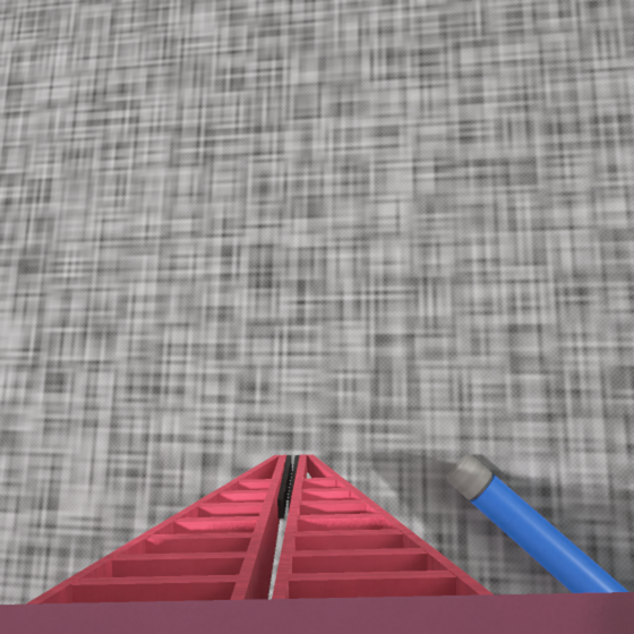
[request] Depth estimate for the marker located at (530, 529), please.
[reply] roughly 0.159 meters
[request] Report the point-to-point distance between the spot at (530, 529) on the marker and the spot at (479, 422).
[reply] roughly 0.034 meters
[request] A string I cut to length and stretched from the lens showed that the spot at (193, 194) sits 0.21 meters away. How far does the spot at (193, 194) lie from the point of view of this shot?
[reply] 0.21 meters
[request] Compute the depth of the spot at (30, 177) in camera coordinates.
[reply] roughly 0.222 meters
